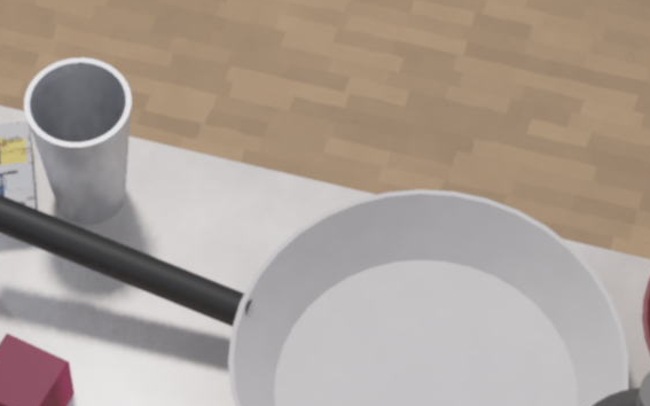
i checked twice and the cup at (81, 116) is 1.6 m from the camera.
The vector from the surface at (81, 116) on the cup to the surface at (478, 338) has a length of 0.3 m.
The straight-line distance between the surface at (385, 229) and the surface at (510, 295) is 0.1 m.
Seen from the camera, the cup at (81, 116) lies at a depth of 1.6 m.
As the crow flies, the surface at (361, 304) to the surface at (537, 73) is 1.2 m.
